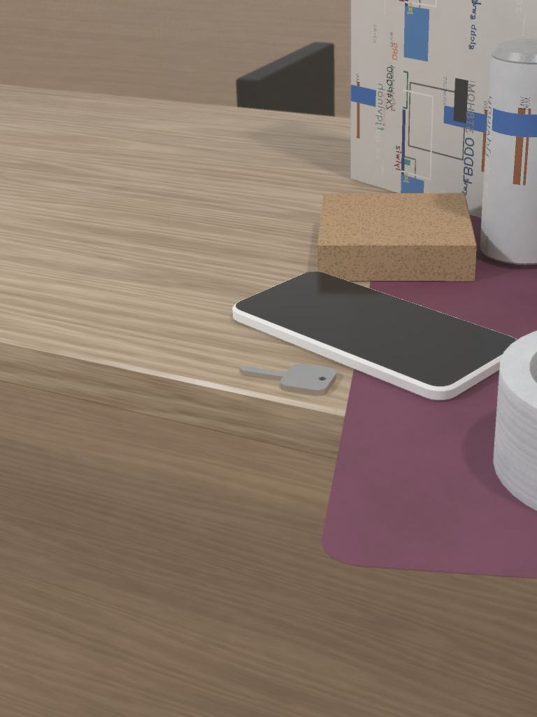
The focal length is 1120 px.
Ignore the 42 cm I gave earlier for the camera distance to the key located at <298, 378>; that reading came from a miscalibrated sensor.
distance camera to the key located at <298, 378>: 58 cm.
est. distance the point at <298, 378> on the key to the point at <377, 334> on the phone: 6 cm.
